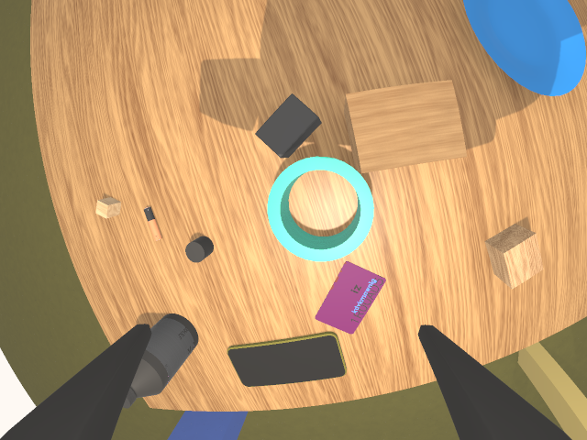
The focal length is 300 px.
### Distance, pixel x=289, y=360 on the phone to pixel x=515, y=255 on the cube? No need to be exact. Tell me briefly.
Close to 0.3 meters.

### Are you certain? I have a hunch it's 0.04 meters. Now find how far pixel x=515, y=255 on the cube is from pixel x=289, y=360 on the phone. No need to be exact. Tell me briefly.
Looks like 0.3 meters.

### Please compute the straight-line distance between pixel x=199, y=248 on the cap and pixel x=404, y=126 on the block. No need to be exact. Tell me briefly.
roughly 0.25 meters

